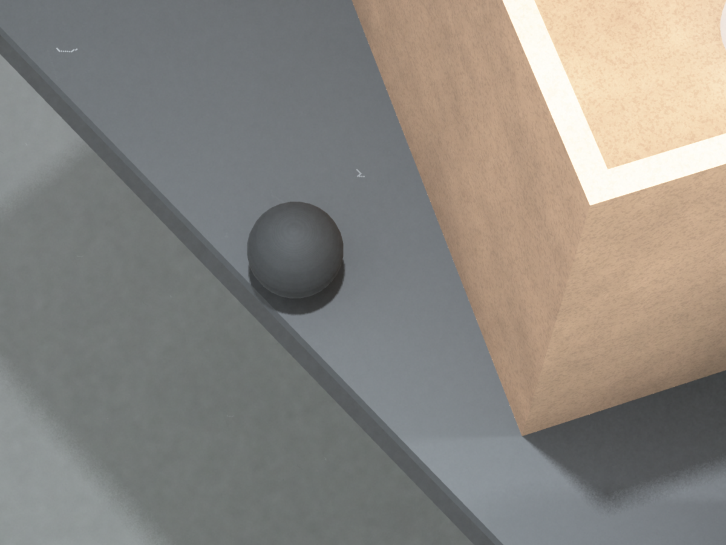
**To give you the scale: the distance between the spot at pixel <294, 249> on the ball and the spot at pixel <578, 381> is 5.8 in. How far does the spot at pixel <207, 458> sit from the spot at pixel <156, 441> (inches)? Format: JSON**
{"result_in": 2}

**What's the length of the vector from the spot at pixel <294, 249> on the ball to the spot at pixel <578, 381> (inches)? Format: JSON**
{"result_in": 5.8}

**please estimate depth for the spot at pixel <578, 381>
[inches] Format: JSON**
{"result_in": 33.3}

